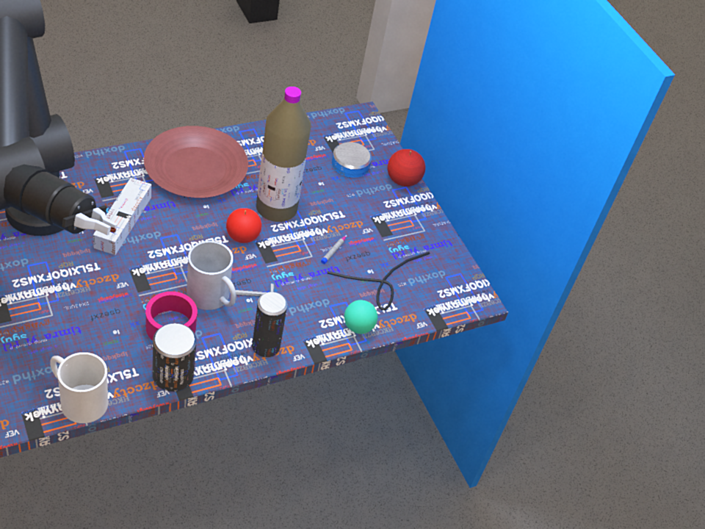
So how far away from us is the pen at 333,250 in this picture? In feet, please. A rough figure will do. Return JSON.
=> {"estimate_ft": 7}
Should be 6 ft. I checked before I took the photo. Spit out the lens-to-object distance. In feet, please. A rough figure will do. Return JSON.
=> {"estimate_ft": 6}
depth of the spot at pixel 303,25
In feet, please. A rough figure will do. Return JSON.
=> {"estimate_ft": 11}
